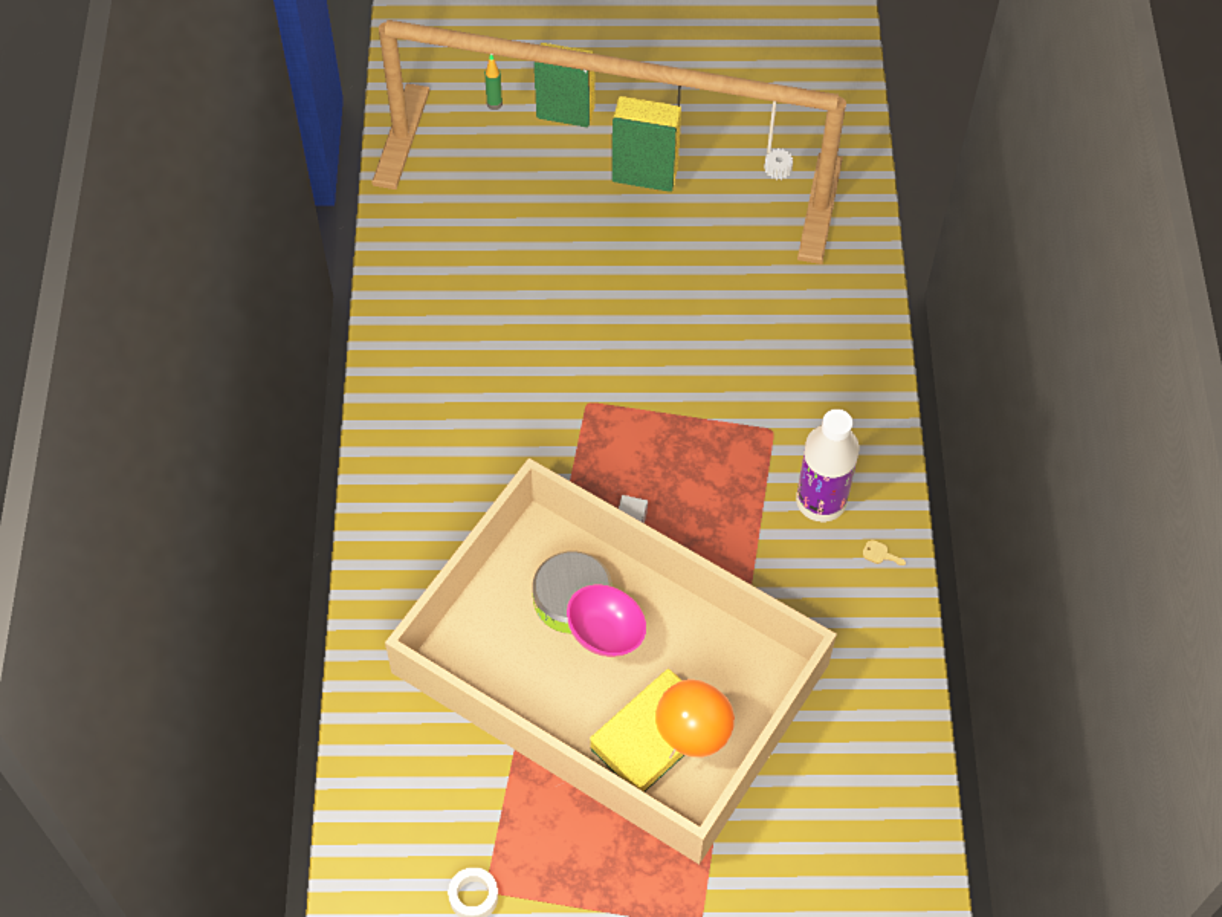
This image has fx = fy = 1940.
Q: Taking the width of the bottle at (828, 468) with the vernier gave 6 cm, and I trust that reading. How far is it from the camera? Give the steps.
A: Actual span = 6.0 cm (your figure)
Edge pixels: (802, 460), (853, 470)
Apparent span = sqrt((853 - 802)**2 + (470 - 460)**2) = 52 px
Distance from the camera = focal length * actual span / apparent span = 1940 * 6.0 / 52 = 223.8 cm
